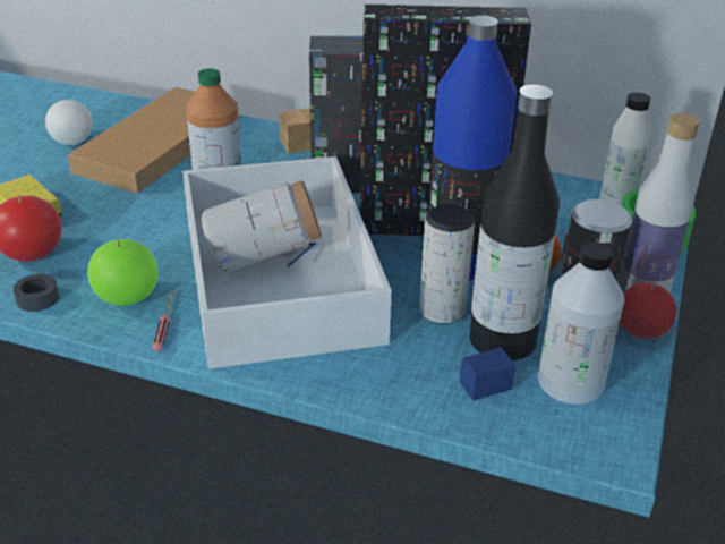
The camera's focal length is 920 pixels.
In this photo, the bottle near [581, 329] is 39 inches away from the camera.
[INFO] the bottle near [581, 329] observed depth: 39 inches.
